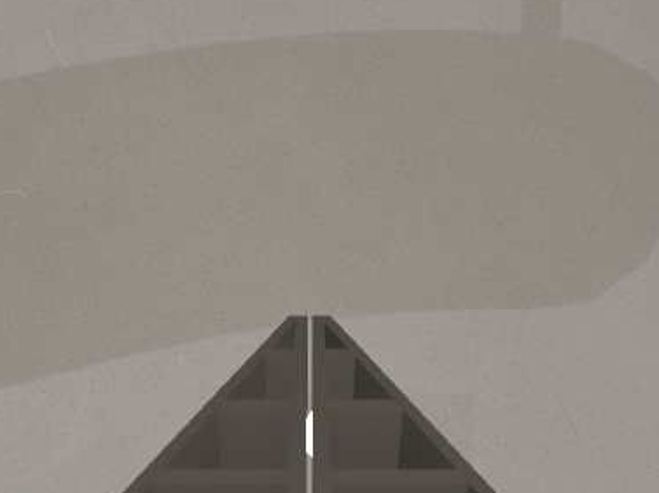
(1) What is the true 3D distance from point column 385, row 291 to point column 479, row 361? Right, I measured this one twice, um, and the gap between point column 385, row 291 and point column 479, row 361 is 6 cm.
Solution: 6 cm
